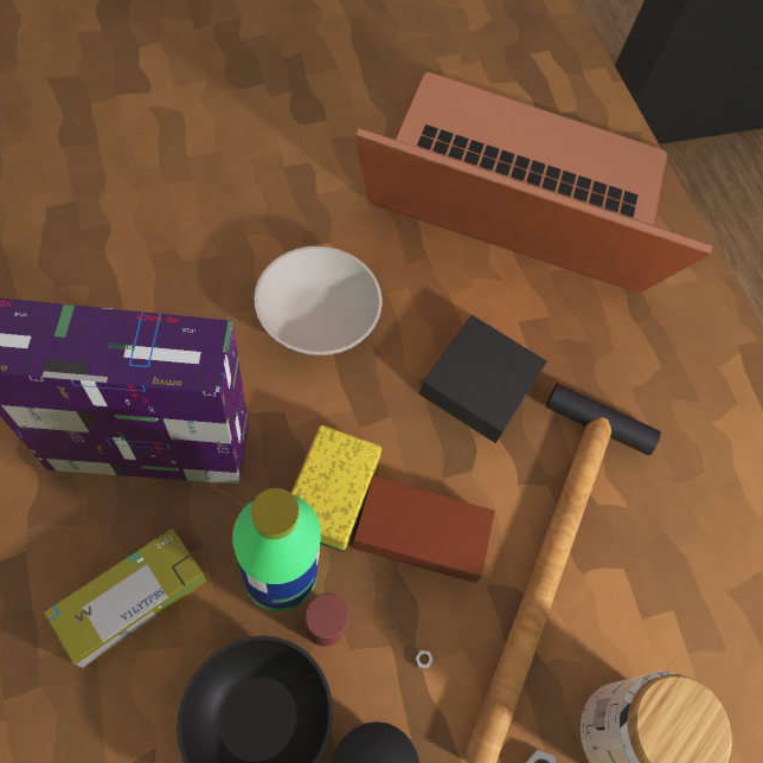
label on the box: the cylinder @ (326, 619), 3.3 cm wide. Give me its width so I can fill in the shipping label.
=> The cylinder @ (326, 619) has a width of 3.3 cm.
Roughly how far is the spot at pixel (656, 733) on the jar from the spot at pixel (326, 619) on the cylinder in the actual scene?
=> Straight-line distance, the spot at pixel (656, 733) on the jar to the spot at pixel (326, 619) on the cylinder: 25.4 cm.
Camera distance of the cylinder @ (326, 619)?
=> The camera is separated from the cylinder @ (326, 619) by 60 cm.
